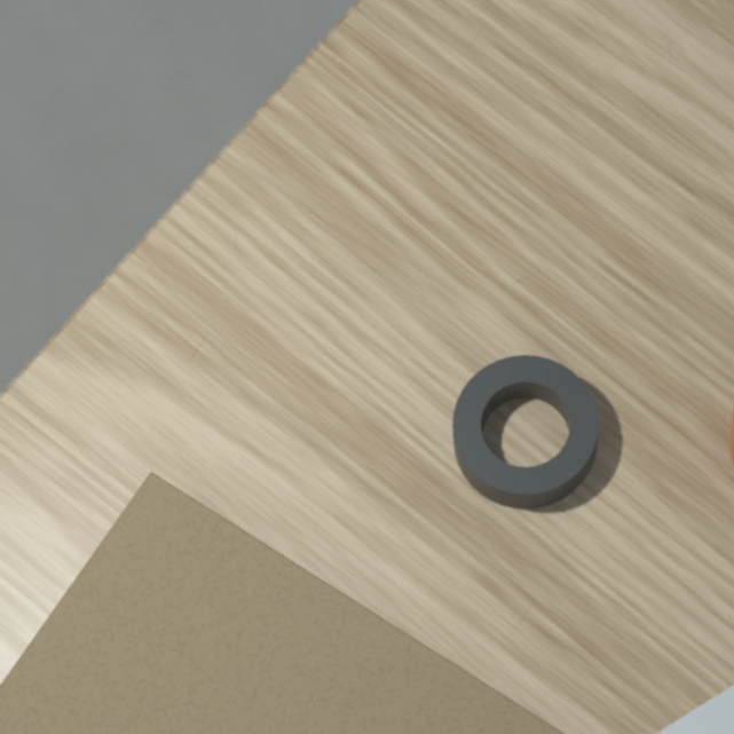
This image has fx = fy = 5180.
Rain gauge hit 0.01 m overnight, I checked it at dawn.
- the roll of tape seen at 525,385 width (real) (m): 0.05
